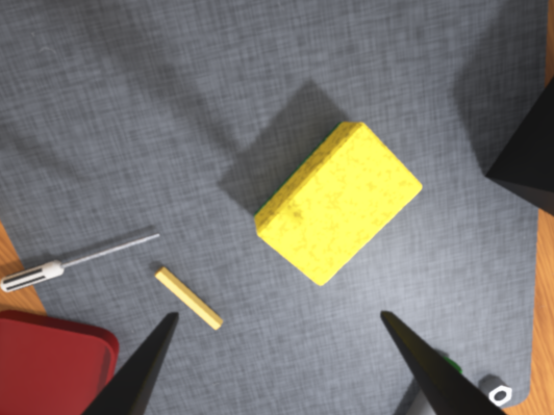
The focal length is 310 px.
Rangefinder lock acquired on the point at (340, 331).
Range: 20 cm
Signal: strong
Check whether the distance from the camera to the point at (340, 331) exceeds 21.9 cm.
no
